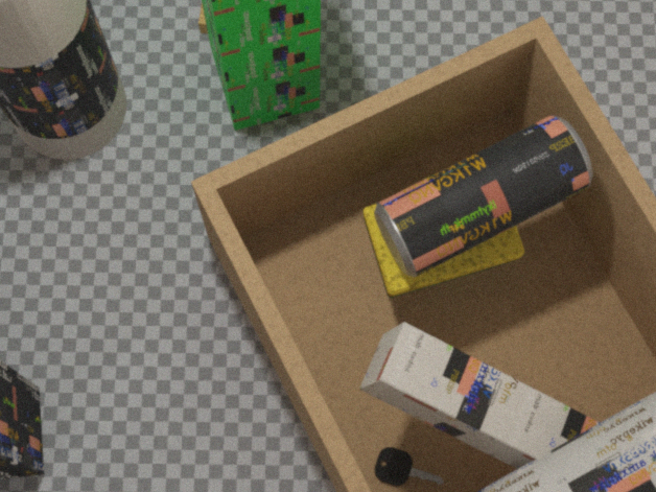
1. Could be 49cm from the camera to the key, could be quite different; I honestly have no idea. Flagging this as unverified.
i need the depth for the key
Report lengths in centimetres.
77.2
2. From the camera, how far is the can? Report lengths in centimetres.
68.4
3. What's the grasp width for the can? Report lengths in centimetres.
5.2
